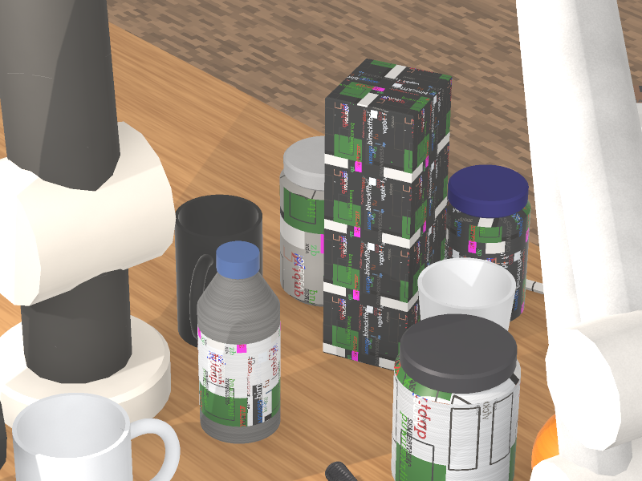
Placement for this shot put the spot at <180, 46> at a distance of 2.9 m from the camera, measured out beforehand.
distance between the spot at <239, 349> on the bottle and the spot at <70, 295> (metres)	0.1
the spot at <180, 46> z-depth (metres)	2.9
